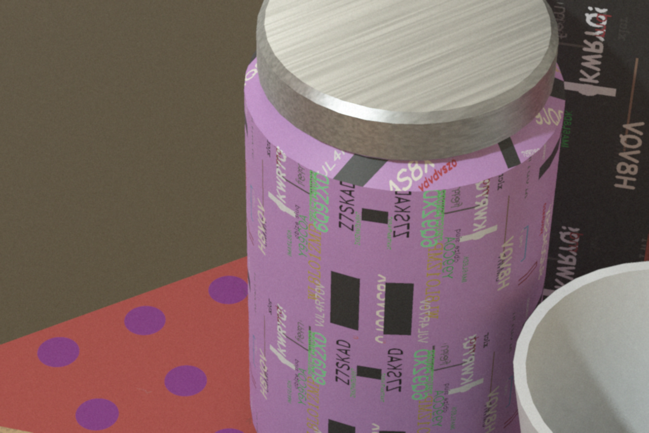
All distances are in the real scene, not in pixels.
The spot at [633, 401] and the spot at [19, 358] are 7.3 inches apart.
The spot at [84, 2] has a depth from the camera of 38 inches.
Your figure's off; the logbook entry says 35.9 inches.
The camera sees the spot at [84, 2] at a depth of 35.9 inches.
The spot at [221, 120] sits 39.2 inches from the camera.
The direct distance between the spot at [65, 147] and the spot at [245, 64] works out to 3.7 inches.
